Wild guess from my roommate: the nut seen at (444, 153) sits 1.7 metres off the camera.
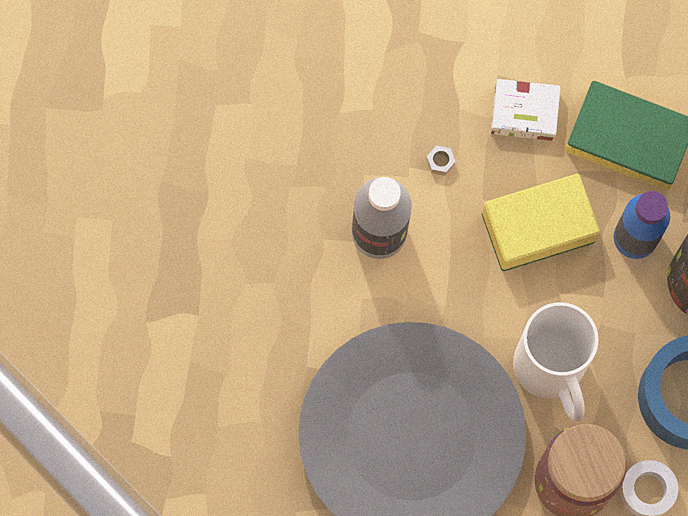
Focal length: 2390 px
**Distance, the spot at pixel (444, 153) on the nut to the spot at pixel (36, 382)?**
I get 0.47 metres.

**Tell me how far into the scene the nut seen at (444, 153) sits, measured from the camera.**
It's 2.43 metres away.

